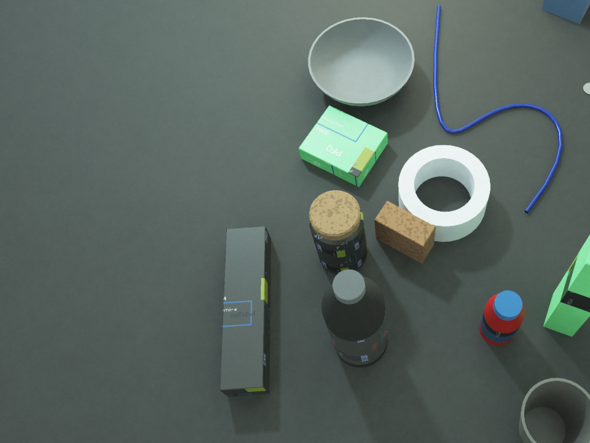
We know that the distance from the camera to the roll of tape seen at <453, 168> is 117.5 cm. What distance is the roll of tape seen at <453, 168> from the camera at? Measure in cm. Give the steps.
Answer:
Distance from the camera = 117.5 cm, as given
No estimate is needed, so the answer is 117.5 cm.
